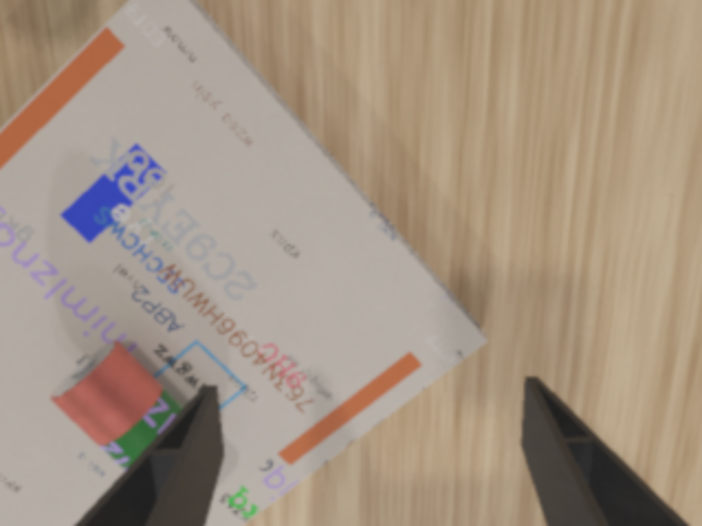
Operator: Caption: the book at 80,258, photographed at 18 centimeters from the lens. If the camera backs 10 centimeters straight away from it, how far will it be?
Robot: That comes to 28 centimeters.
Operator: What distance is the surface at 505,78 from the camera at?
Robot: Relative to the camera, the surface at 505,78 sits at a depth of 17.5 centimeters.
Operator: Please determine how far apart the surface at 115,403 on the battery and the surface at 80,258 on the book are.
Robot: The direct distance between the surface at 115,403 on the battery and the surface at 80,258 on the book works out to 3.5 centimeters.
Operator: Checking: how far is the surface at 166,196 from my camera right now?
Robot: The range from the camera to the surface at 166,196 is 17.5 centimeters.
